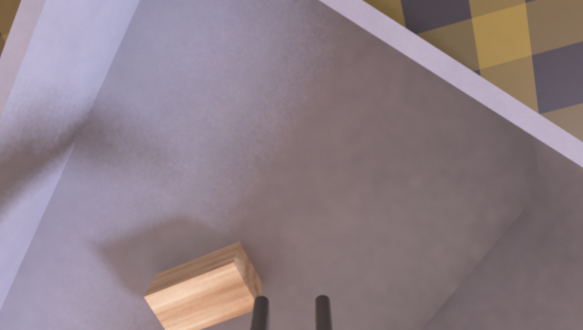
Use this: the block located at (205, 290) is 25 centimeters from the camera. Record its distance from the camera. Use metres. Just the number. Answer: 0.25
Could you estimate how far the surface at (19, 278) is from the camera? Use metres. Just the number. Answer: 0.277
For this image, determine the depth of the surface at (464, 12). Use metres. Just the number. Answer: 0.222
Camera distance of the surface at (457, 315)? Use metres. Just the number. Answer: 0.257
